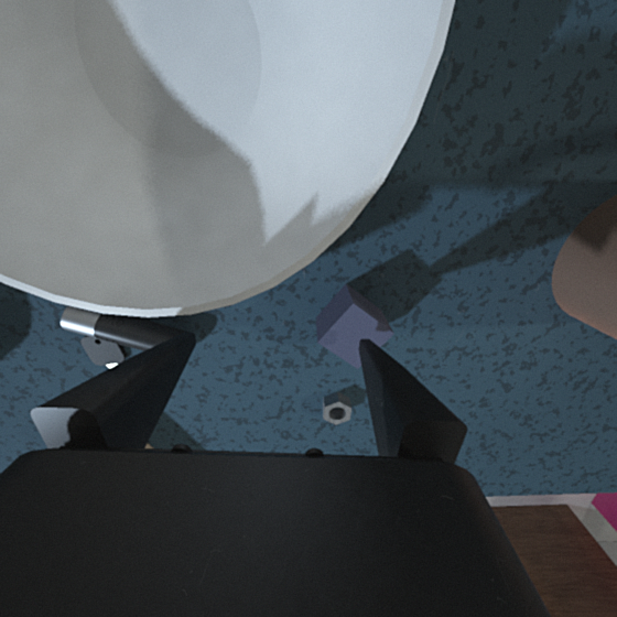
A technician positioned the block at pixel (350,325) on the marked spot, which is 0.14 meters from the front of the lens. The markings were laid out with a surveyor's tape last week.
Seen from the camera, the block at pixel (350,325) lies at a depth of 0.14 meters.
